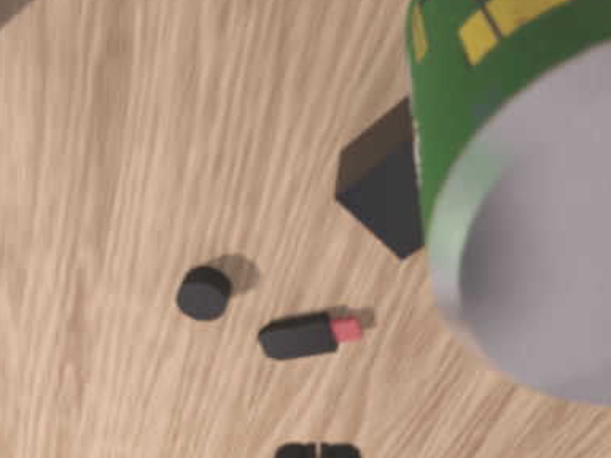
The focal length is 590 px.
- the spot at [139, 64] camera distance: 7.9 inches
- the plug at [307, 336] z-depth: 9.9 inches
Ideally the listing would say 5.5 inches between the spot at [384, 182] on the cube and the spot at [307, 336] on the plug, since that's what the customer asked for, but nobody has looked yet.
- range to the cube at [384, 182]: 7 inches
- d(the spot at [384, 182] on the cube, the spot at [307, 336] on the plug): 3.9 inches
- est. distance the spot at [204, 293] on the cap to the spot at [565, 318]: 6.8 inches
